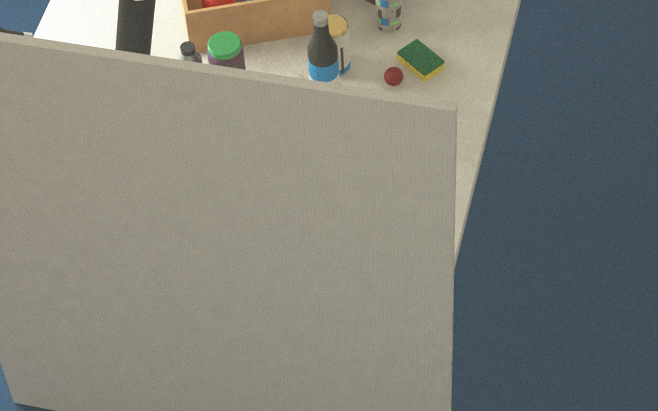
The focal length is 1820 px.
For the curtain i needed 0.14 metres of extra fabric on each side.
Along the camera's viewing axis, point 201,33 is 3.74 metres out.
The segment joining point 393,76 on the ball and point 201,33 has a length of 0.41 metres.
